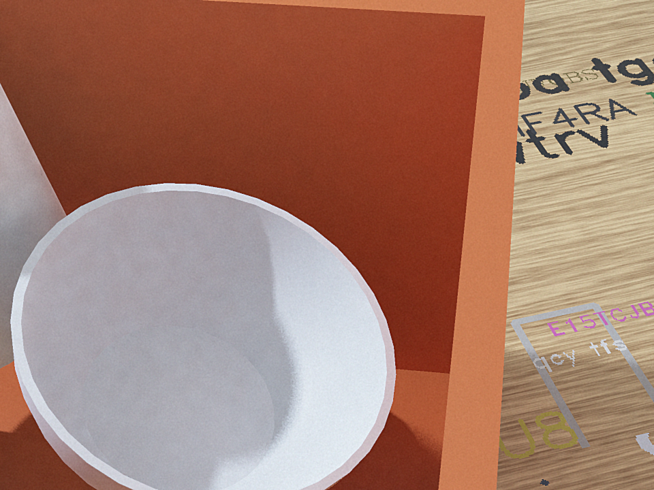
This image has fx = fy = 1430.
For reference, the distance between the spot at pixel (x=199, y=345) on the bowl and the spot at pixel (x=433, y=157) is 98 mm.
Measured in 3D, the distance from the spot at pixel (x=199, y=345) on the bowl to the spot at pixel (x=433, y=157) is 98 mm.
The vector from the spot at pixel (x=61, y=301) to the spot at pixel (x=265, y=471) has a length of 77 mm.
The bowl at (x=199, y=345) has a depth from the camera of 436 mm.
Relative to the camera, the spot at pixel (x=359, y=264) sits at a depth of 496 mm.
